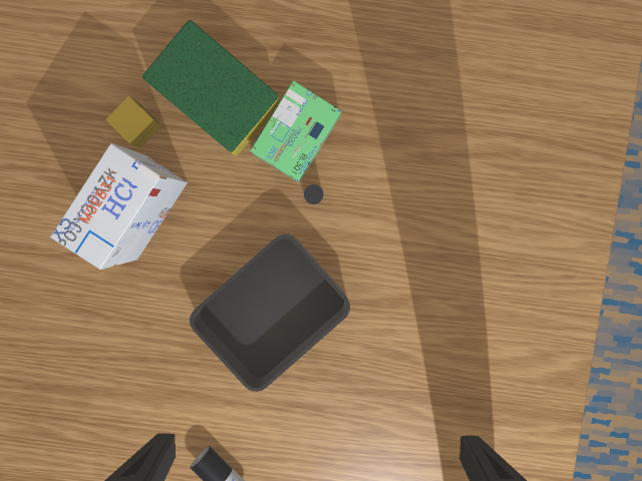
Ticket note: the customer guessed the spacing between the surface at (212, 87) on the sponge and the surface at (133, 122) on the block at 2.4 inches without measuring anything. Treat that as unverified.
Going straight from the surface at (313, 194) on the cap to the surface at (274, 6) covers 7.2 inches.
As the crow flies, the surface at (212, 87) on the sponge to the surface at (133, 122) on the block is 3 inches.
